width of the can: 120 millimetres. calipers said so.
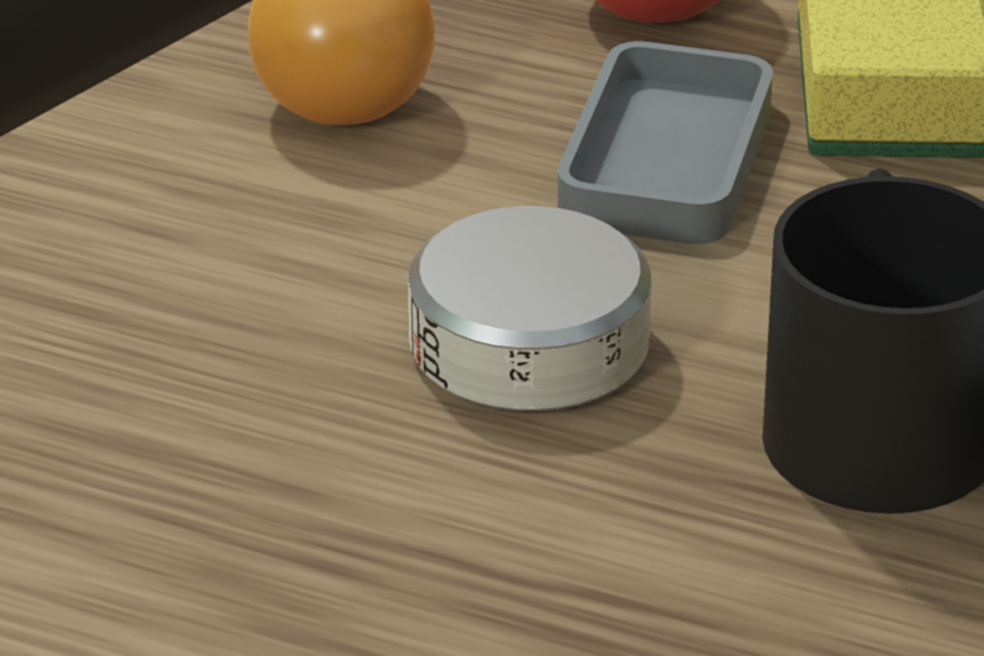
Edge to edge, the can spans 120 millimetres.
